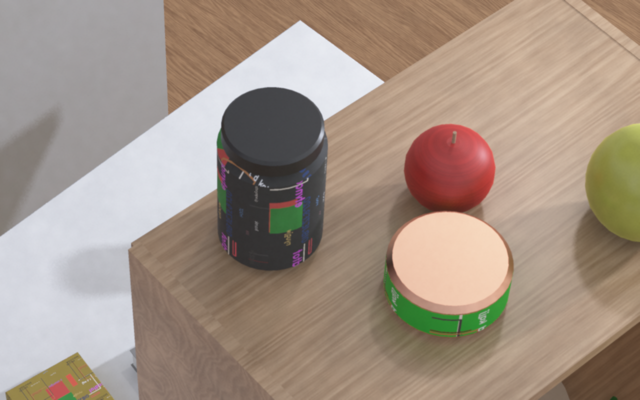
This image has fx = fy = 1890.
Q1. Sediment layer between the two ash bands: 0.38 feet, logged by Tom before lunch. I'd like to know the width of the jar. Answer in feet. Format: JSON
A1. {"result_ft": 0.2}

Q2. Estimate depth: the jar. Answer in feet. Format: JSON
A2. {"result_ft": 3.9}

